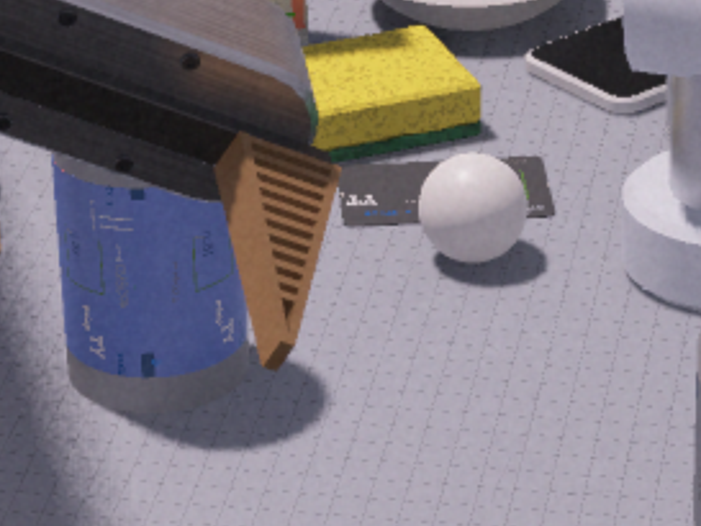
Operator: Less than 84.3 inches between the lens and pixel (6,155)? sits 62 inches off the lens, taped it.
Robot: Yes
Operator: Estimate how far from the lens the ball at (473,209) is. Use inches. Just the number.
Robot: 56.8
